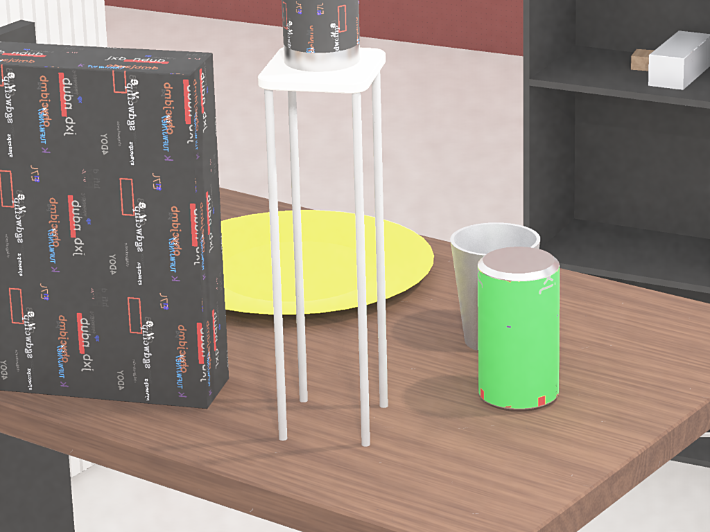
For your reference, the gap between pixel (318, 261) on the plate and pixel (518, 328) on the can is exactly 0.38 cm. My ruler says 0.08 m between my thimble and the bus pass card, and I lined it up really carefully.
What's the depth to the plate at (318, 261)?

approximately 2.31 m

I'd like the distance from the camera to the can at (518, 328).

approximately 1.97 m

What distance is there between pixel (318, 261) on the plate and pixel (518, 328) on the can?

0.38 cm can't be right. It looks like about 0.38 m.

